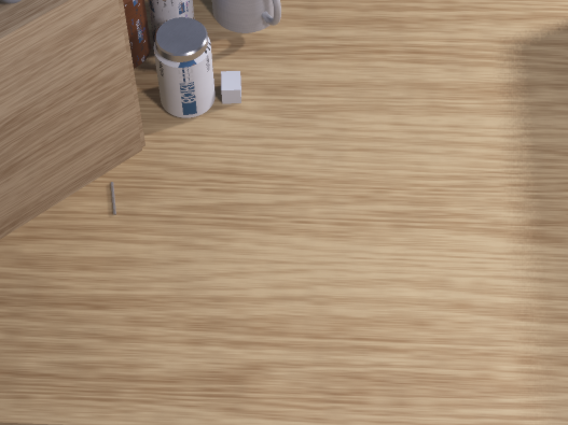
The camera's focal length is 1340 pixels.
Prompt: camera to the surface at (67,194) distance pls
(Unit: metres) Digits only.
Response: 1.64

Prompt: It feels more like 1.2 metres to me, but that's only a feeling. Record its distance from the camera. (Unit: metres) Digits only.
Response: 1.64

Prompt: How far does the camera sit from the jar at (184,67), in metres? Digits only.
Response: 1.63

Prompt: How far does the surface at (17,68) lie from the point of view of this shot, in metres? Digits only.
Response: 1.43

